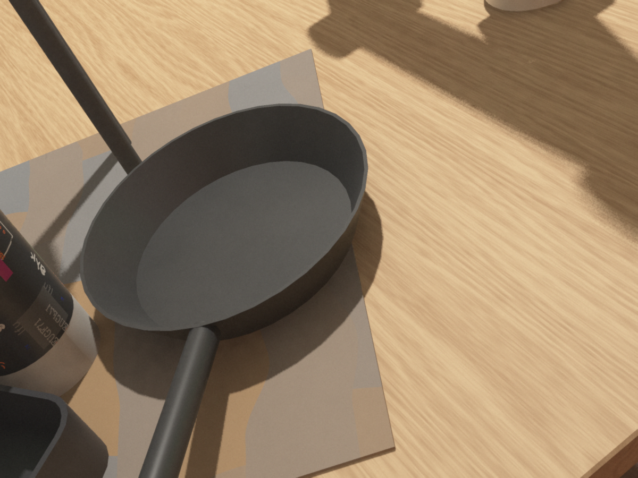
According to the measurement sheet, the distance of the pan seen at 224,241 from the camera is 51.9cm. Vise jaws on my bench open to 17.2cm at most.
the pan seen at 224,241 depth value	51.9cm
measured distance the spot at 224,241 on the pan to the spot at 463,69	18.4cm
